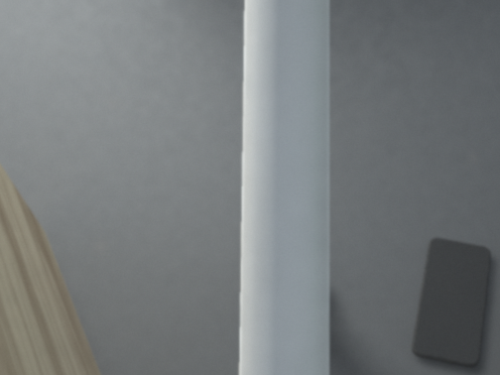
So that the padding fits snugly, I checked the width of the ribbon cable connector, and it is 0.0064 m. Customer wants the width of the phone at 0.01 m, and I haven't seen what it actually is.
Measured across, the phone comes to 0.07 m.
